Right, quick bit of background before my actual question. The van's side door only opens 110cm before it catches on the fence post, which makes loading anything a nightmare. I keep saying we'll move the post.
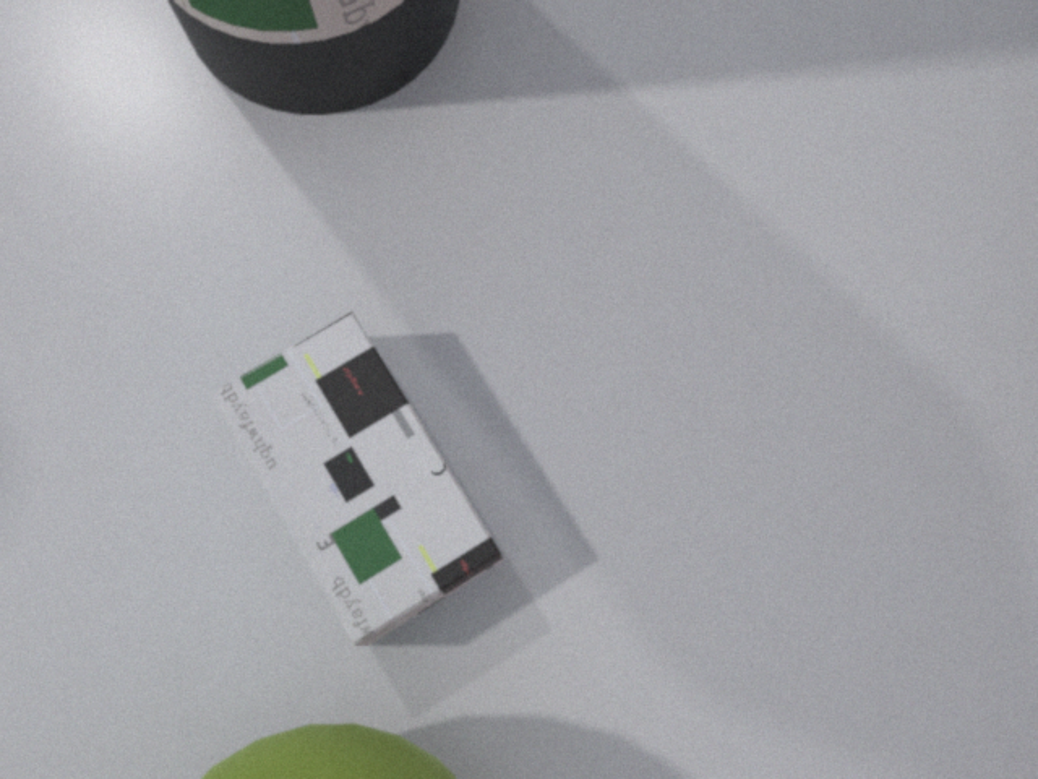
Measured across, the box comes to 4.2cm.
